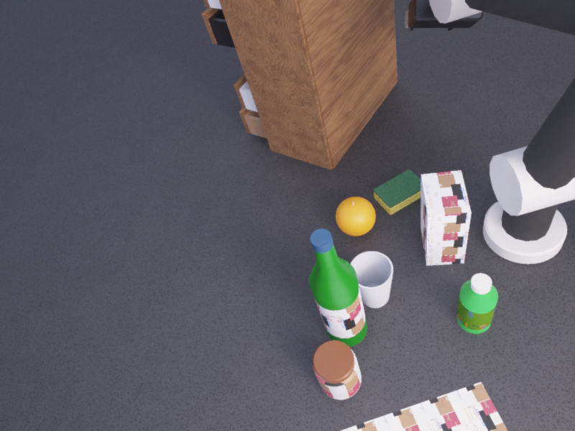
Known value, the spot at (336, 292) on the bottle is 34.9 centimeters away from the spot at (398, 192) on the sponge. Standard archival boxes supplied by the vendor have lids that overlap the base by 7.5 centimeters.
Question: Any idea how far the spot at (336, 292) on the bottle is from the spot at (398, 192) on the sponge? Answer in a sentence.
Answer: A string stretched from the spot at (336, 292) on the bottle to the spot at (398, 192) on the sponge would measure 34.9 centimeters.

